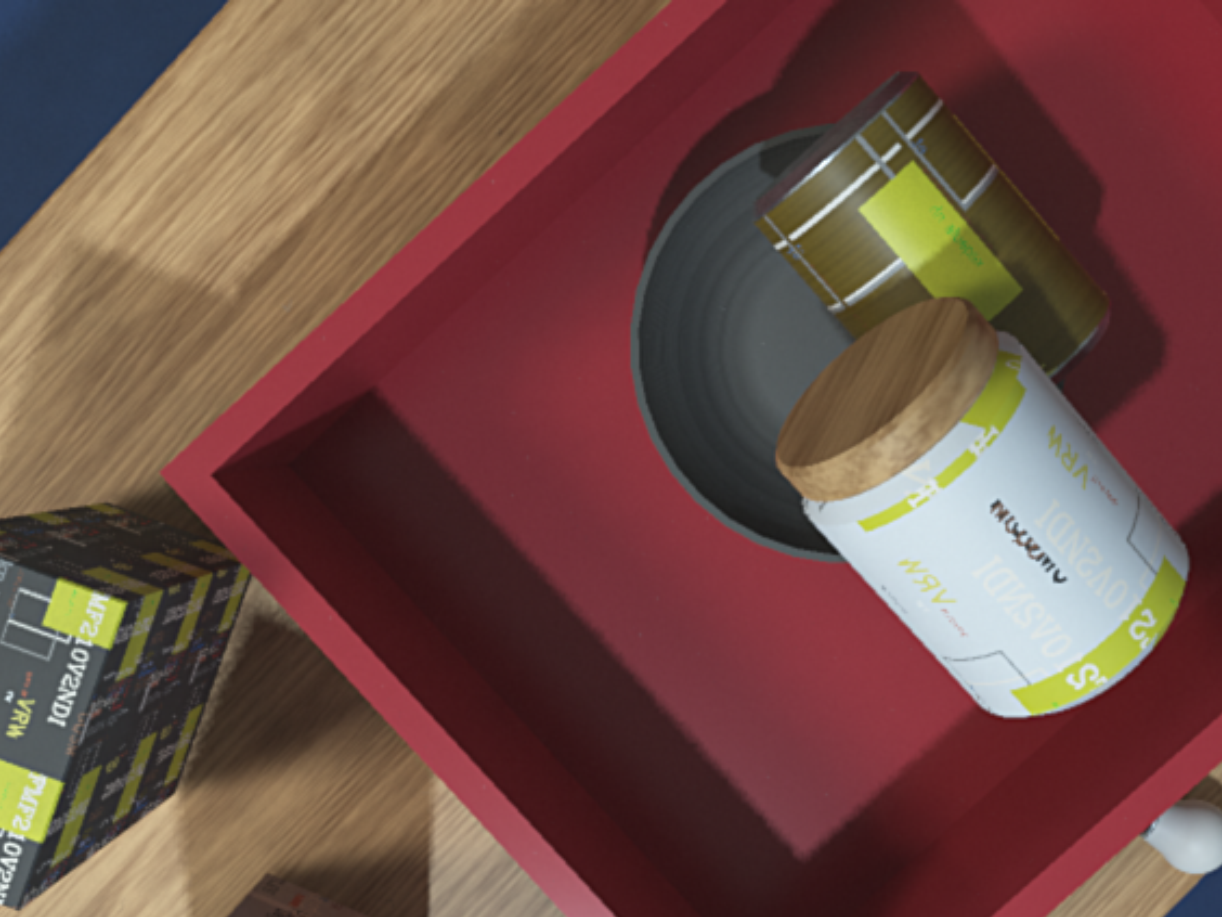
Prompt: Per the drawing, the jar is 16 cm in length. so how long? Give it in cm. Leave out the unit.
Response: 16

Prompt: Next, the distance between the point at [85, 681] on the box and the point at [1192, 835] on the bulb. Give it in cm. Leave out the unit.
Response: 49

